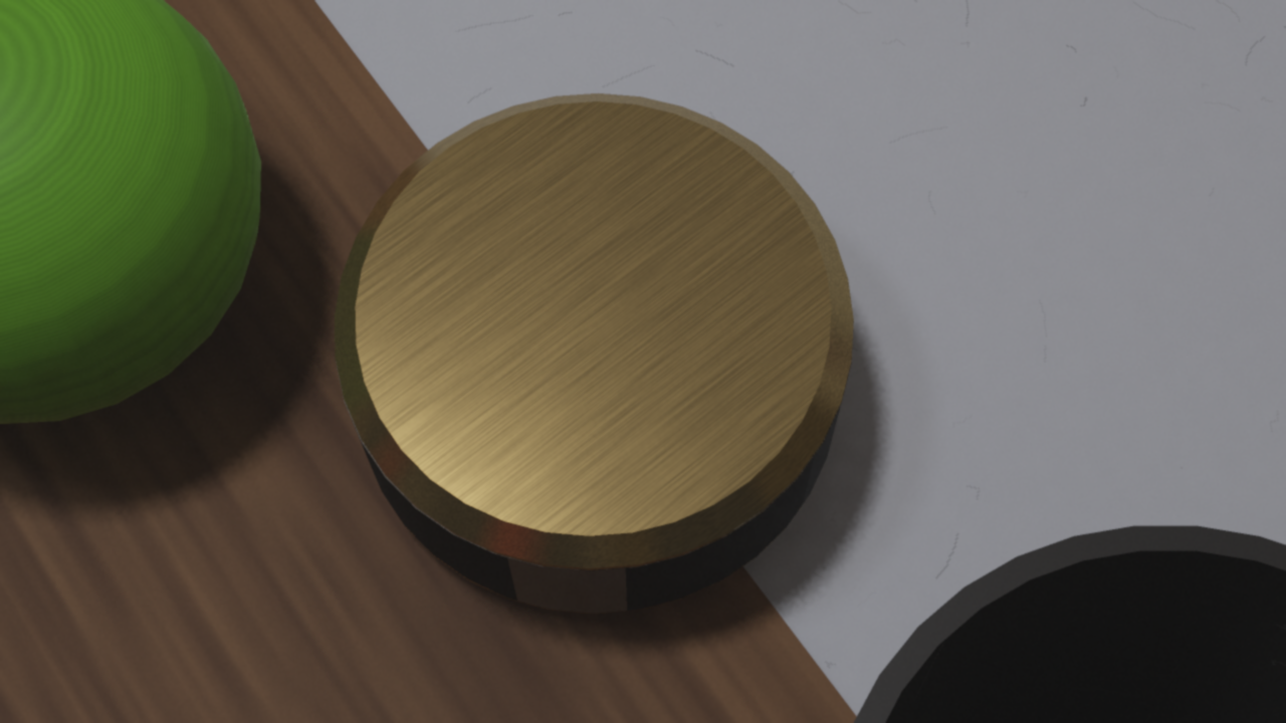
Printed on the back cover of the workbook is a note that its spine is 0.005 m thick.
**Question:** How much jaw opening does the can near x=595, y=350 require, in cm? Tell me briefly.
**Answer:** Close to 8.3 centimeters.

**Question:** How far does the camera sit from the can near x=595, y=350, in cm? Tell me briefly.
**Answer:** That's 29.7 centimeters.

